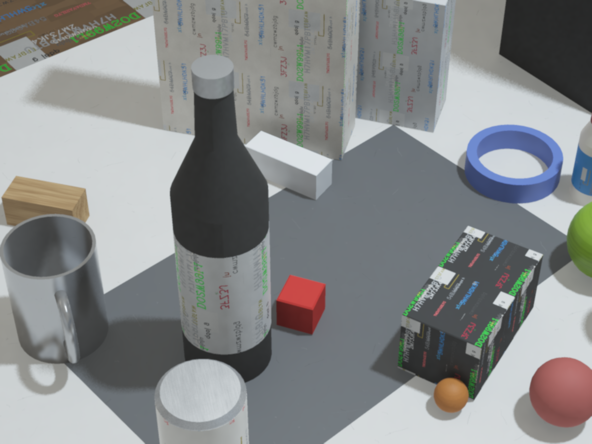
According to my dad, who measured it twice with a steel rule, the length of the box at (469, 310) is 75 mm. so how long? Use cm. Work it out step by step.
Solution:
Physical size = 7.5 cm (your figure)
Answer: 7.5 cm
